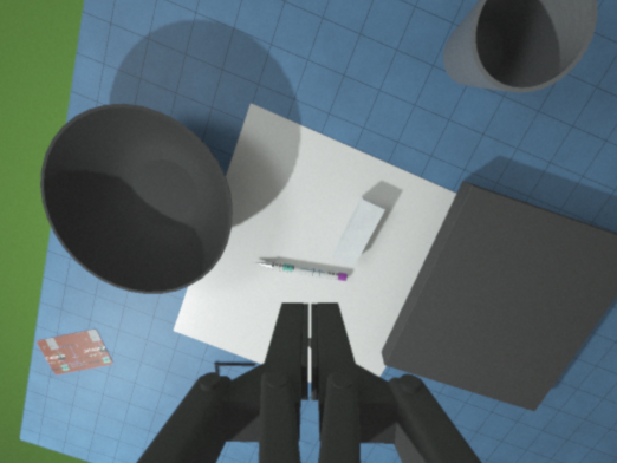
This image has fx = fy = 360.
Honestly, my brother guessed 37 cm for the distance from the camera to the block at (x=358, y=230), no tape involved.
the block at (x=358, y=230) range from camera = 36 cm
